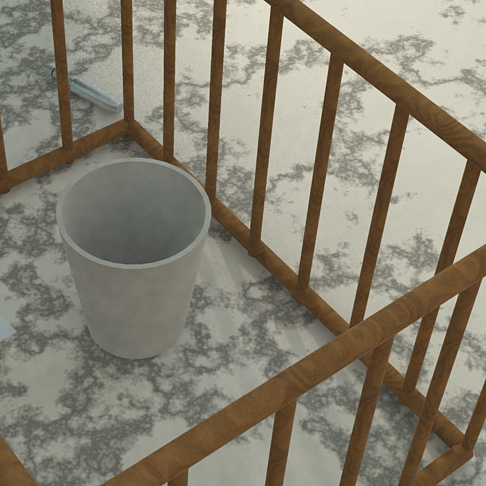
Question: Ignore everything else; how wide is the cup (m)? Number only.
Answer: 0.078

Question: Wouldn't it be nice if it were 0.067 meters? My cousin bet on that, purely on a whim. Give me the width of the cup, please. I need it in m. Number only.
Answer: 0.078

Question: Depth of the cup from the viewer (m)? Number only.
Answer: 0.647

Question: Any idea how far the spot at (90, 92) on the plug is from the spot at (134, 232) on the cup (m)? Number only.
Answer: 0.173

